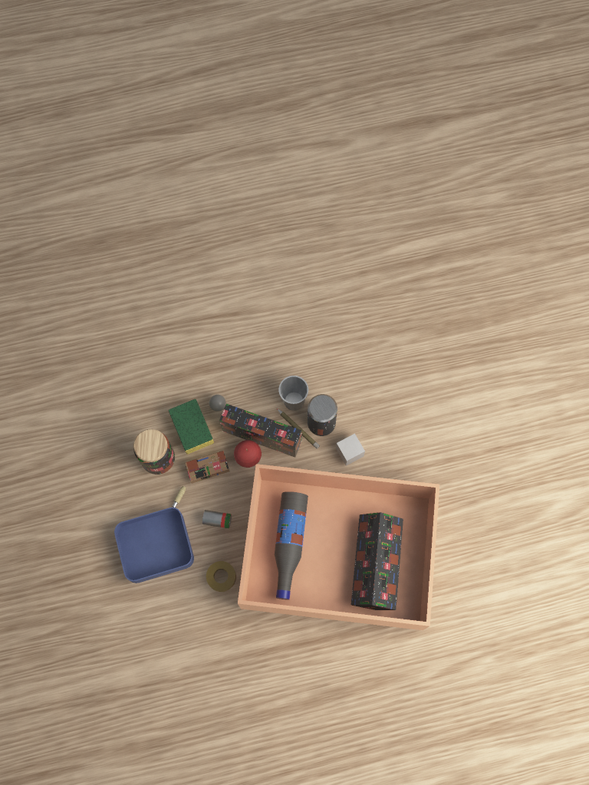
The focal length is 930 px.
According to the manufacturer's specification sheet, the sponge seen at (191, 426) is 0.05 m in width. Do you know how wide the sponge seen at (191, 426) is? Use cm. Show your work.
True size = 5.0 cm (from the question)
There's nothing to calculate: the width is 5.0 cm.
